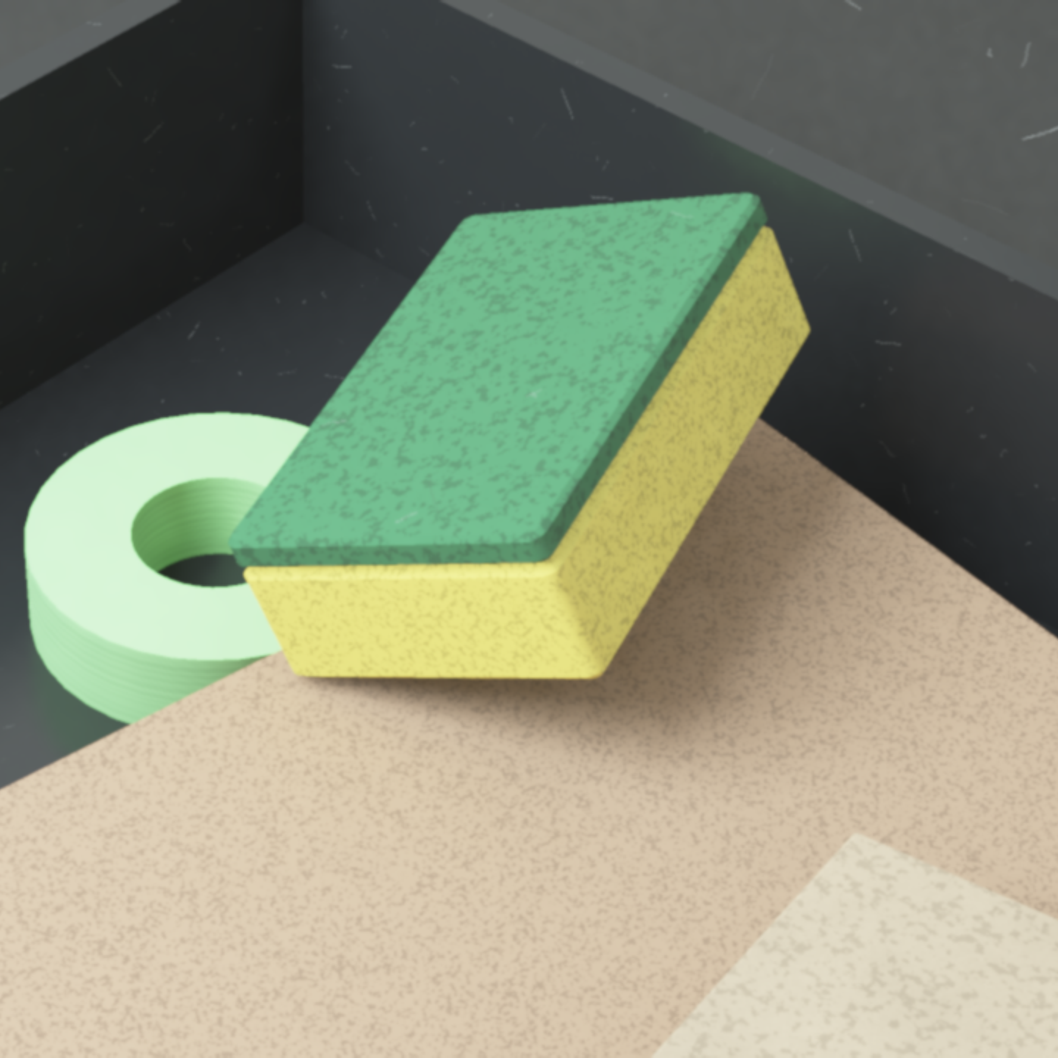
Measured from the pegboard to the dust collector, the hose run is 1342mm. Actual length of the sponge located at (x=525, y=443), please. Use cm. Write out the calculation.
Depth ≈ 59.5 cm
Endpoints: (362, 677), (718, 196)
Size in pixels = √((718 - 362)² + (677 - 196)²) = 598 px
Focal length ≈ 3470 px
Real size = depth × size in pixels / focal length = 59.5 × 598 / 3470 = 10.3 cm
